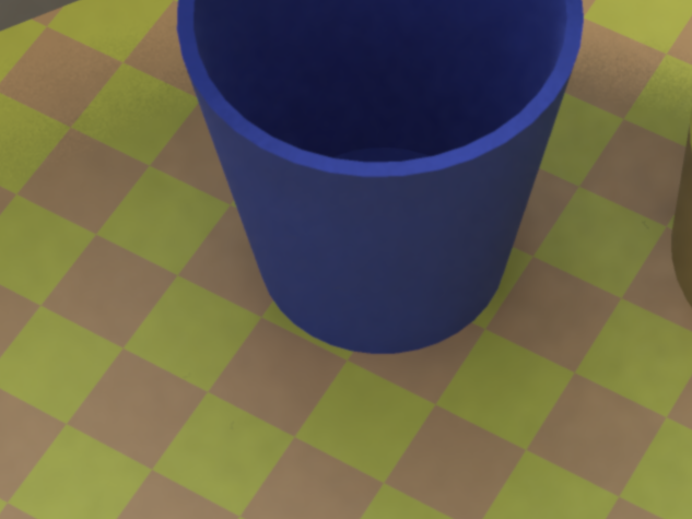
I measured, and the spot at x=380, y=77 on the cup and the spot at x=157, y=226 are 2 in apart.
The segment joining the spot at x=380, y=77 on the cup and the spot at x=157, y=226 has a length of 2 in.
